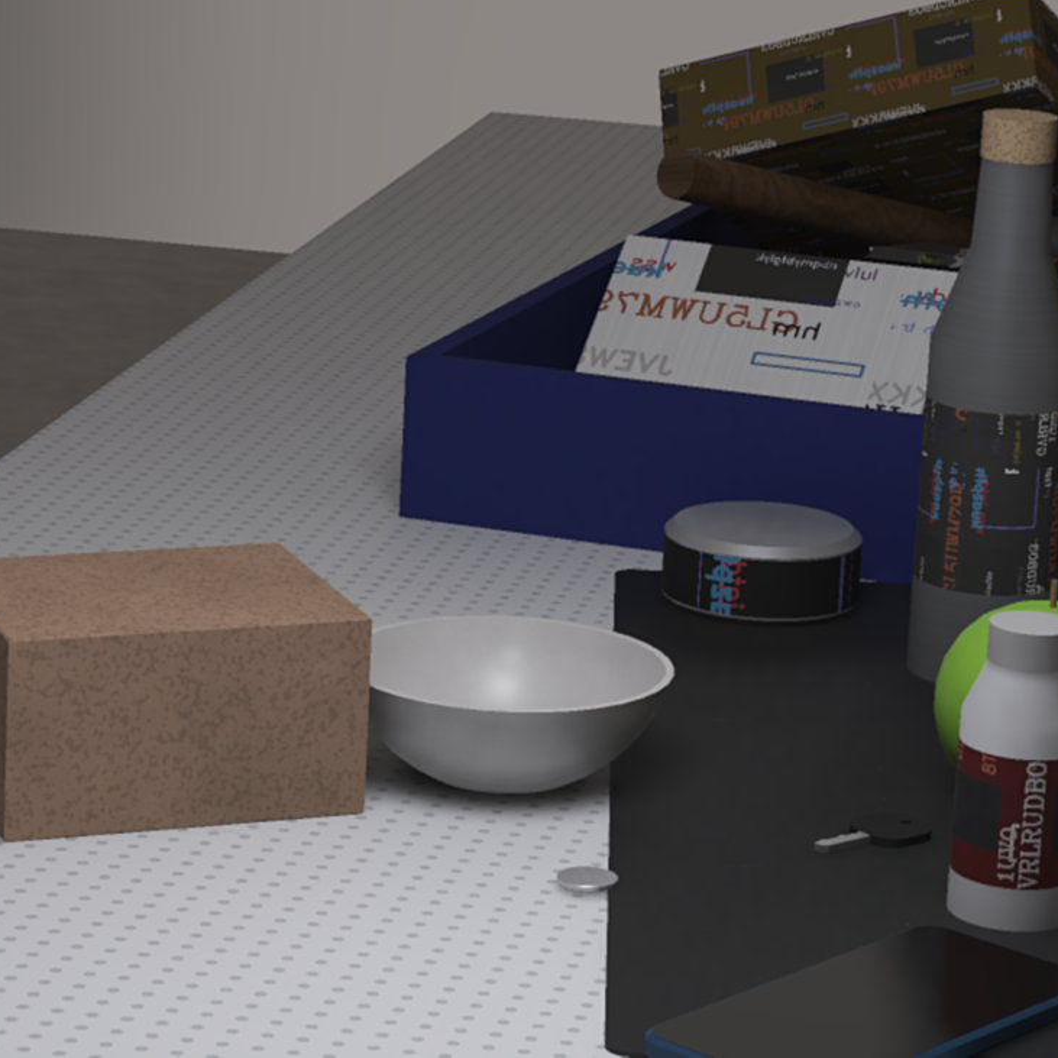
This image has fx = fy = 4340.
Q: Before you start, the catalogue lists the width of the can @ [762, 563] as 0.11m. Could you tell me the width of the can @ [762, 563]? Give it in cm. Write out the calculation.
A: Actual span = 11.0 cm (from the question)
So the width is 11.0 cm.
